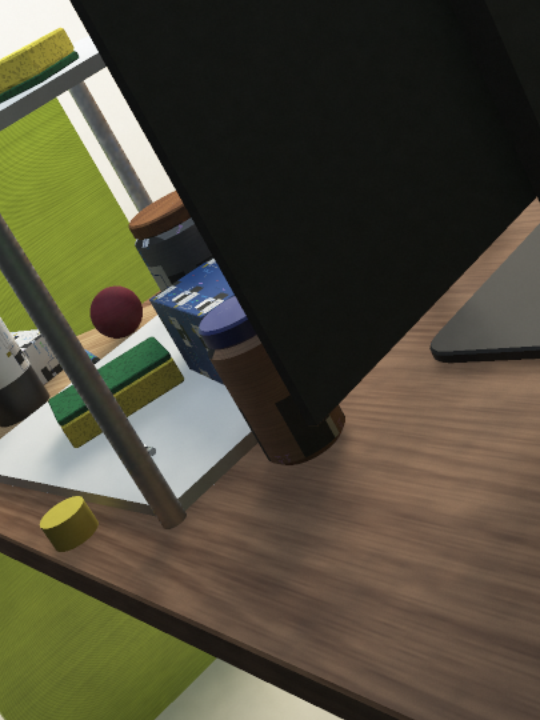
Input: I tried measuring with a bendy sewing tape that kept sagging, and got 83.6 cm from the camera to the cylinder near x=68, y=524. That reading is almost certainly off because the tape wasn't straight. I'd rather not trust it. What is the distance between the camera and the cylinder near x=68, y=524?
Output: 83.1 cm
